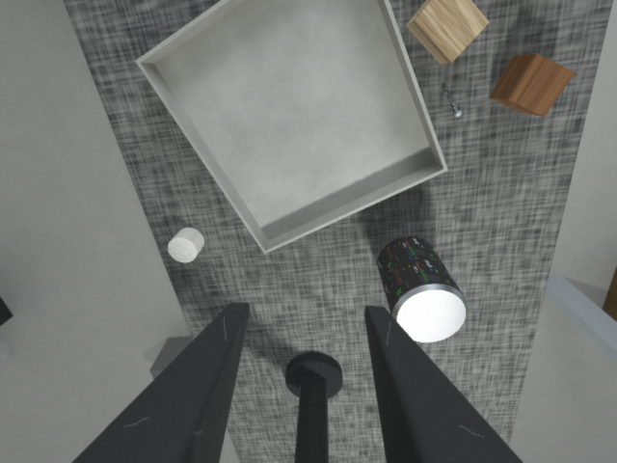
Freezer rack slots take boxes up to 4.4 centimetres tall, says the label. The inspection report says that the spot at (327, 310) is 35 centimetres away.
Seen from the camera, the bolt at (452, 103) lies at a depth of 25 centimetres.
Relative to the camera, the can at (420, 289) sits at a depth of 23.3 centimetres.
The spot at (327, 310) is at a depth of 35 centimetres.
